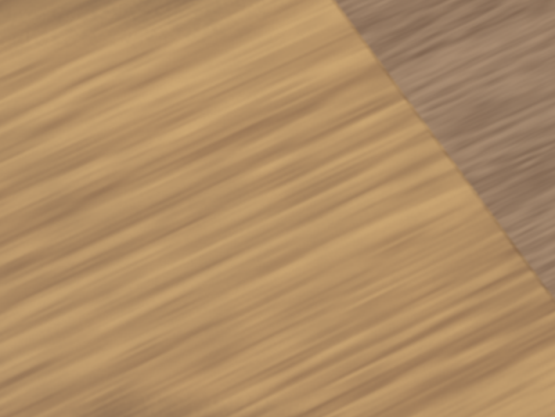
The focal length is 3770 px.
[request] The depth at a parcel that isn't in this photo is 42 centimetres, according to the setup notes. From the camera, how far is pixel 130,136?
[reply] About 114.5 centimetres.
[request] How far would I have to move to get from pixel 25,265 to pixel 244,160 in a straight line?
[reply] About 7.7 centimetres.
